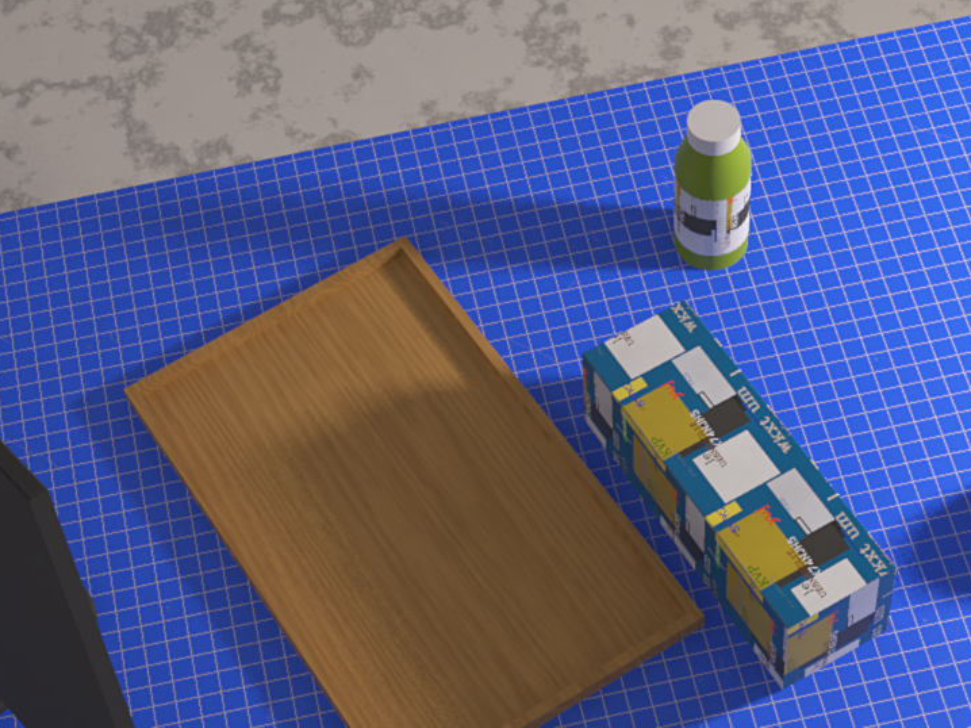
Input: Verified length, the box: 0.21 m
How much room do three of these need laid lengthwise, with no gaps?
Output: 0.63 m.
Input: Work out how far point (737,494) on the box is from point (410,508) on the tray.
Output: 0.19 m.
